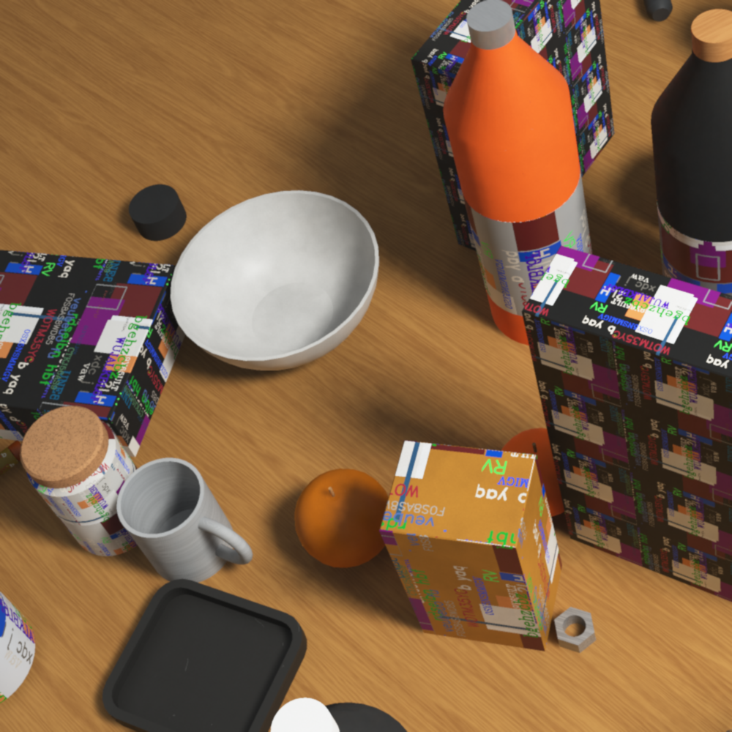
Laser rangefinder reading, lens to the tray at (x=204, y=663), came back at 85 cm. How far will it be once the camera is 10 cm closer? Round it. Going by the figure you gave, it's 75 cm.
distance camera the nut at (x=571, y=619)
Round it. Depth: 81 cm.
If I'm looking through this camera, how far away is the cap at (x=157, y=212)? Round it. Depth: 105 cm.
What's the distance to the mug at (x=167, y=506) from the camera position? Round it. That's 90 cm.
